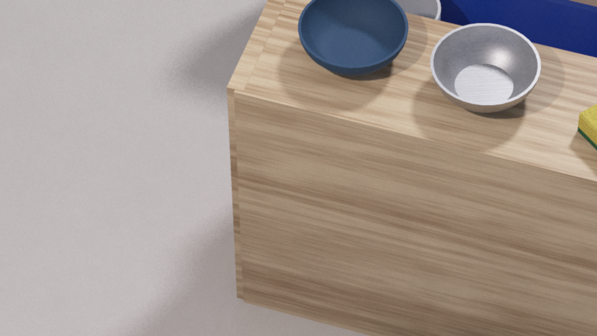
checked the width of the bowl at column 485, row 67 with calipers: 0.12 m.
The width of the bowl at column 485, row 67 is 0.12 m.
